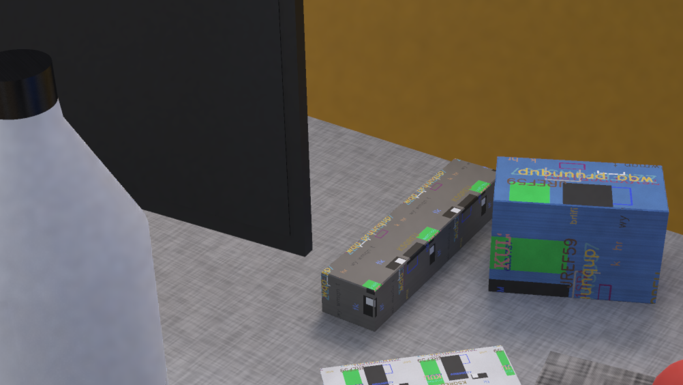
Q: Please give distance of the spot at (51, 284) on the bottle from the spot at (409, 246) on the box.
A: 41.8 centimetres
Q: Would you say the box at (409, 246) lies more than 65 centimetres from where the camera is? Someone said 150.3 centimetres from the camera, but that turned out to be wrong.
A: Yes
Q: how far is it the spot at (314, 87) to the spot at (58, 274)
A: 99.9 centimetres
